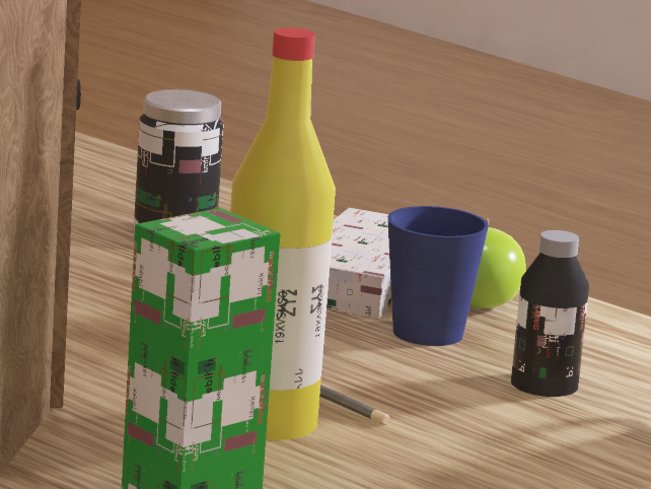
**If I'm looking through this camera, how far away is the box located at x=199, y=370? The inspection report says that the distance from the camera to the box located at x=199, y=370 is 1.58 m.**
1.58 m

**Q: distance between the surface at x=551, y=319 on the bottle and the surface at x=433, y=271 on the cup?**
0.12 m

